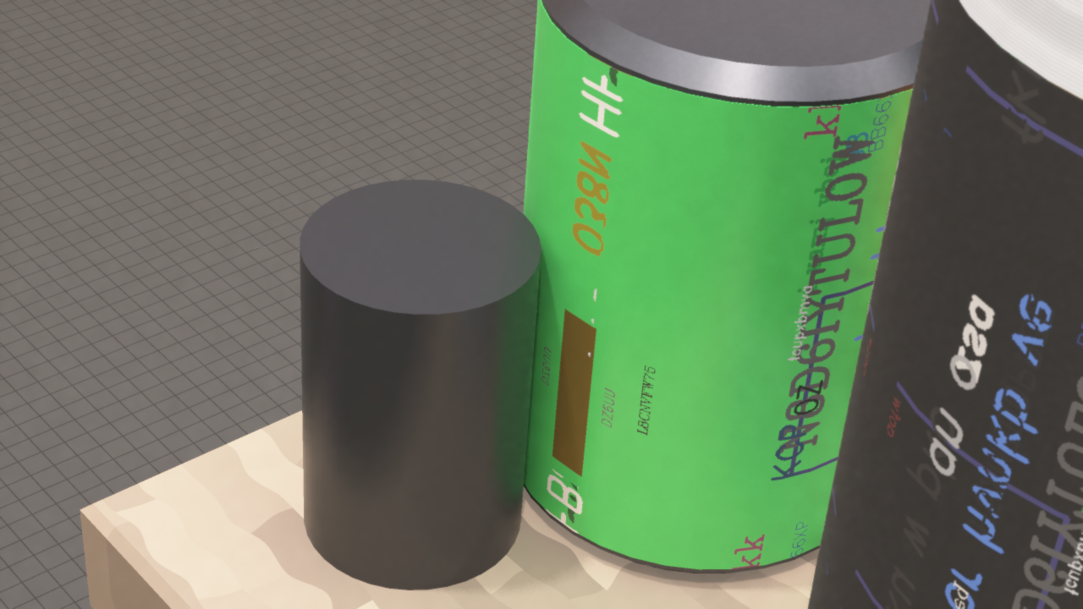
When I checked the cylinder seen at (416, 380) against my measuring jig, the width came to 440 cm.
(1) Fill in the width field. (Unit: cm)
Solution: It looks closer to 4.1 cm, so I'd double-check that 440 cm.
